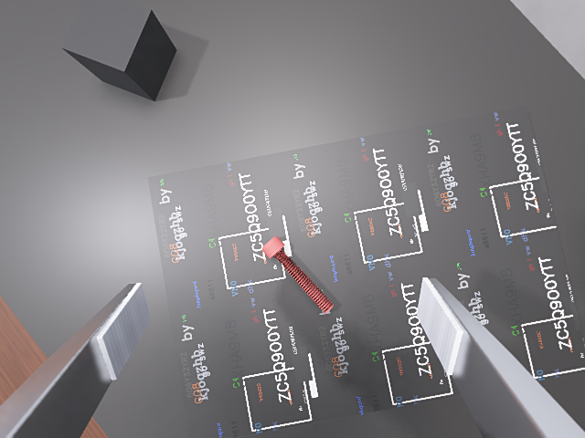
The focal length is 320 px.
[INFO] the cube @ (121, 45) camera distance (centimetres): 17.9
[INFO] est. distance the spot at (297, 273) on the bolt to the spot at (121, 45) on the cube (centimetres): 16.3
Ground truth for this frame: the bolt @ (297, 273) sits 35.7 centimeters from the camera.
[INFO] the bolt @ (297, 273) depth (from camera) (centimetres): 35.7
